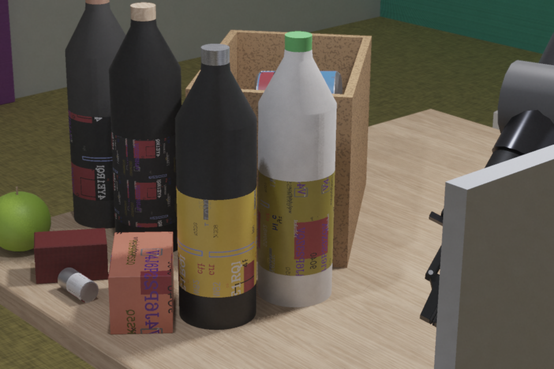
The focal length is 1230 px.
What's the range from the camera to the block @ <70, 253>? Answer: 1.47 metres
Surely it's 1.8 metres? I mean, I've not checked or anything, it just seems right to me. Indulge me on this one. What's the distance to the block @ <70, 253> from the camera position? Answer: 1.47 metres
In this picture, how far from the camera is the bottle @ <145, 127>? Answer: 1.49 metres
